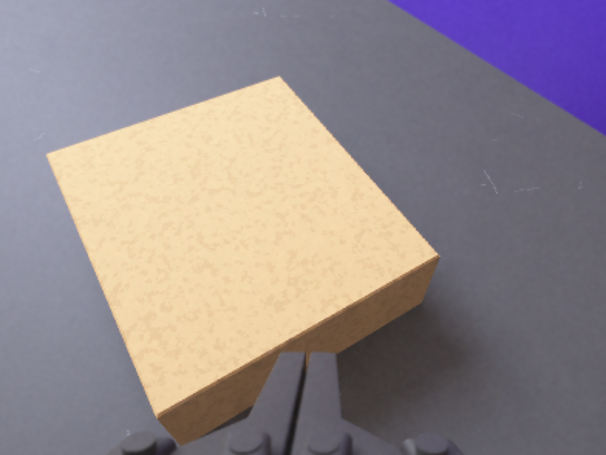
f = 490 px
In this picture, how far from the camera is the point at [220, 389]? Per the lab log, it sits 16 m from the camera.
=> That 16 m doesn't fit this picture. I'd estimate 16cm.
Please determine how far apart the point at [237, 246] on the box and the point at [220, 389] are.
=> 5cm
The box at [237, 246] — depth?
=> 18cm
